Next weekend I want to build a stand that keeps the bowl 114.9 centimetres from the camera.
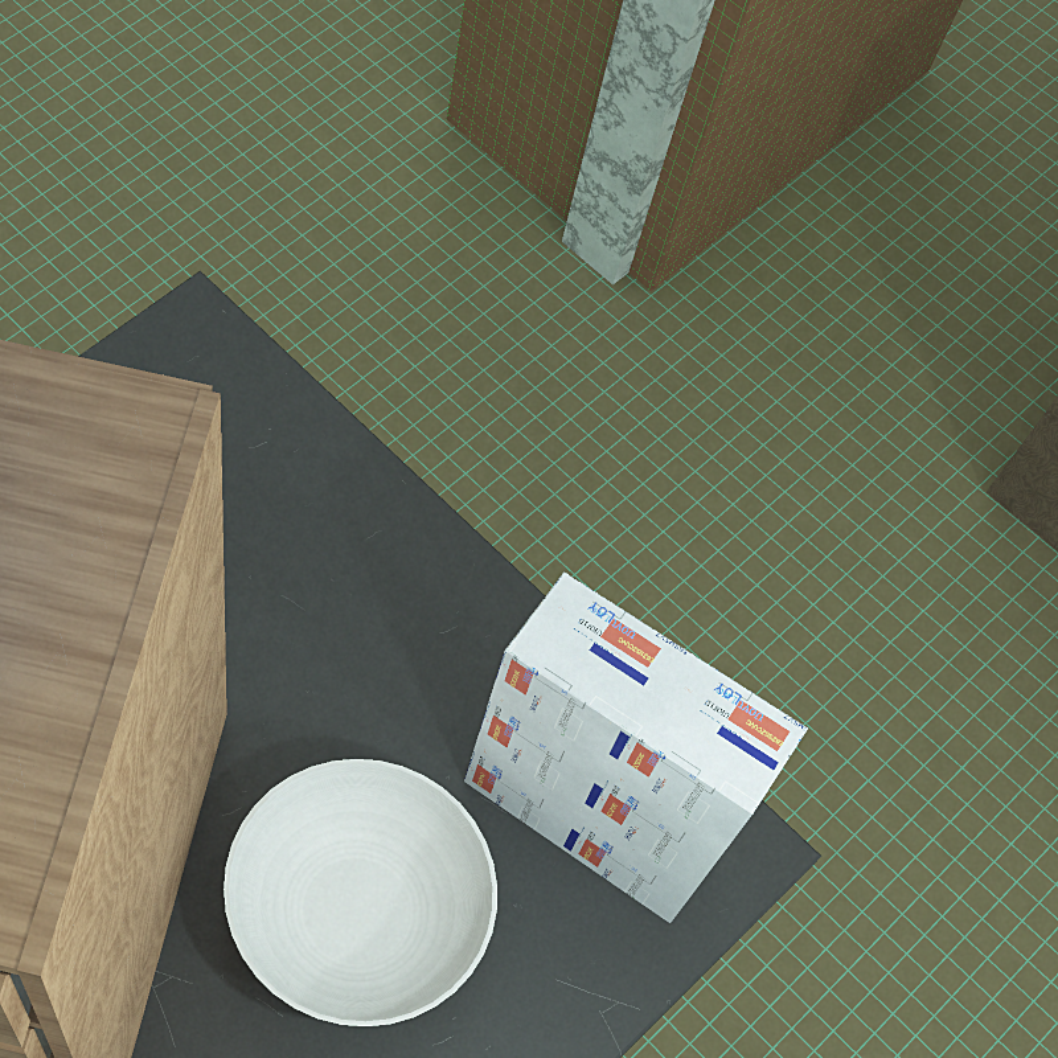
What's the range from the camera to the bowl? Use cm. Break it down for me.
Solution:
True size ≈ 16.7 cm
Opposite edges: (224, 892), (496, 892)
Size in the image = 496 - 224 = 272 px
Focal length ≈ 1800 px
Distance from the camera = focal length · true size / size in the image = 1800 · 16.7 / 272 = 110.5 cm
